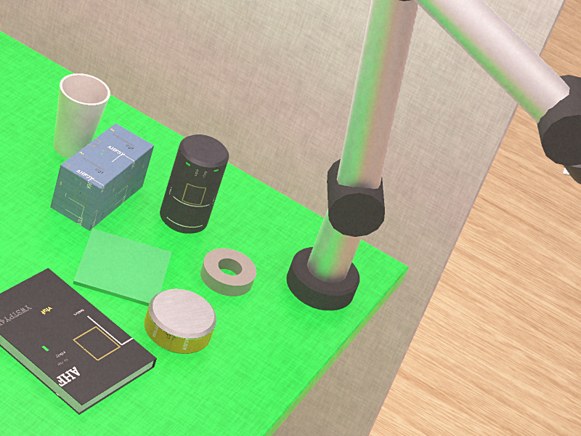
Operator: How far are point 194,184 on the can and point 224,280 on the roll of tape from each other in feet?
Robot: 0.4 ft
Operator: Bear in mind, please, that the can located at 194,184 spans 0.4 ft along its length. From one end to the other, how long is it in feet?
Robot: 0.4 ft
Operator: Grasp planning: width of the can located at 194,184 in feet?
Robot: 0.2 ft
